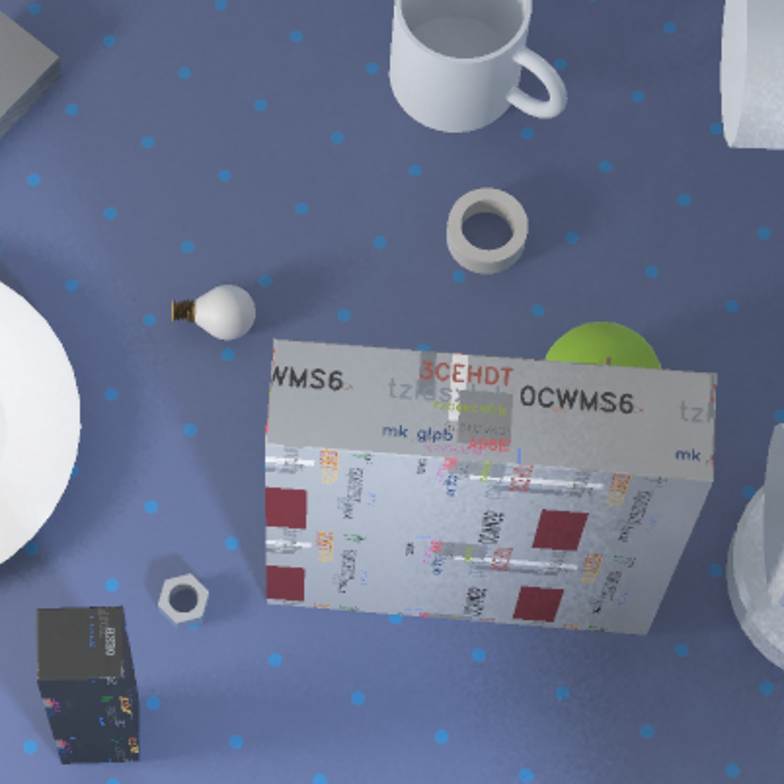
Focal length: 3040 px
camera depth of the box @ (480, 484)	4.9ft
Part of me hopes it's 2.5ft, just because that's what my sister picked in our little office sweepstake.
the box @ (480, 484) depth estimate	4.9ft
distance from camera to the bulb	5.7ft
